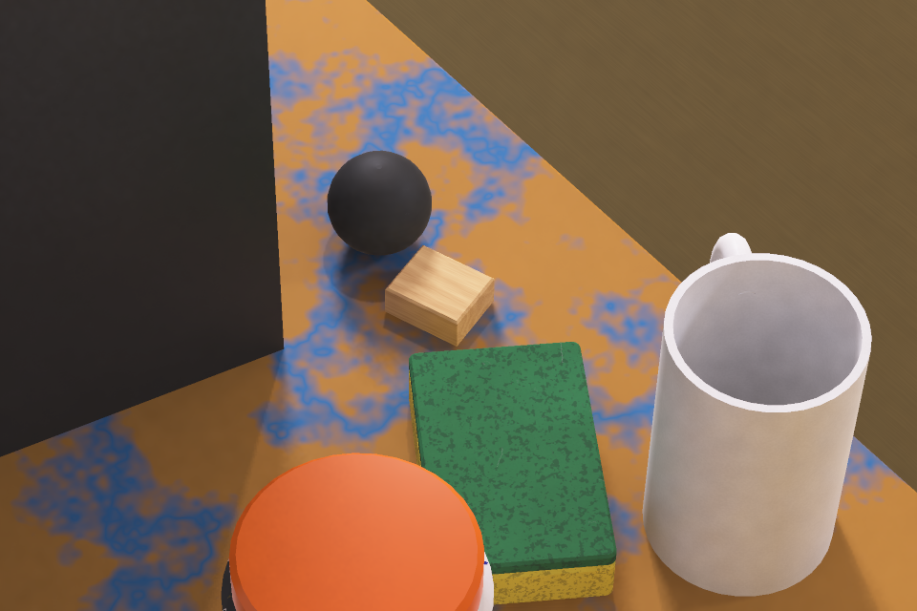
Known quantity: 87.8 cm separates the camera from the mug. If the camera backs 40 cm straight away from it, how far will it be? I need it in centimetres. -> 127.8 cm
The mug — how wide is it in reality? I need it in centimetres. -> 6.6 cm
